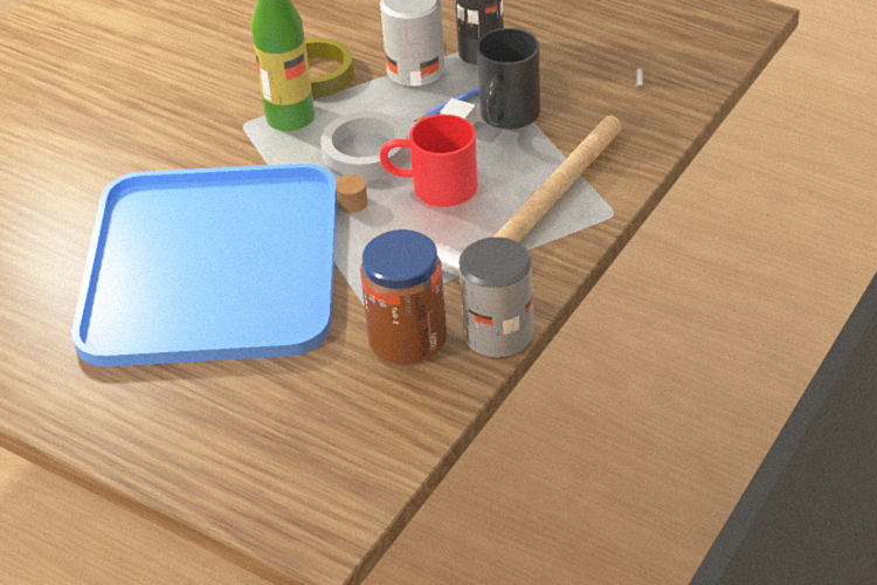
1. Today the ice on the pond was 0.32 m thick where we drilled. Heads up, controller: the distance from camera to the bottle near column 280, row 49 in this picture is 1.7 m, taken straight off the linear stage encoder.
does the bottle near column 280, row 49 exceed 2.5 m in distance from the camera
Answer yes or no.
no
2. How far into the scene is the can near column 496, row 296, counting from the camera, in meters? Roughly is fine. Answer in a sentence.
The depth is 1.5 m.
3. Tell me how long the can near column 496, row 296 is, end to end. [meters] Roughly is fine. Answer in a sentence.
It's 0.1 m long.
